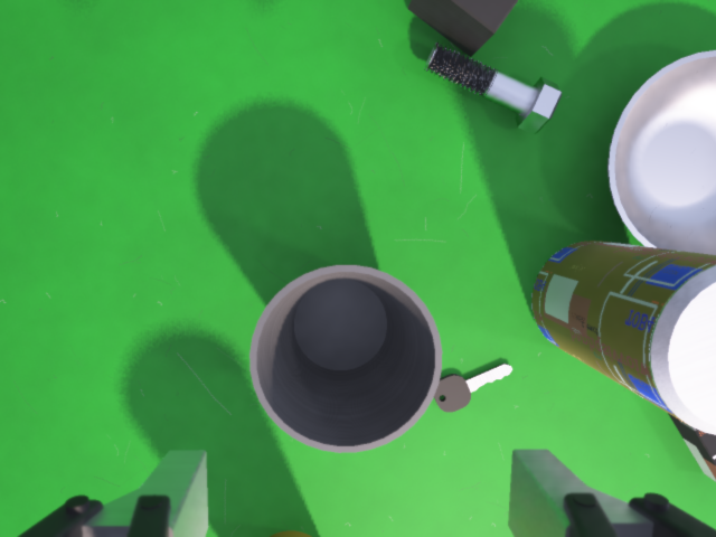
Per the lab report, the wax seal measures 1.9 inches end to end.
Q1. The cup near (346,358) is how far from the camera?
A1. 12.4 inches

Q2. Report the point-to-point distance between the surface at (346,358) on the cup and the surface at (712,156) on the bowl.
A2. 9.2 inches

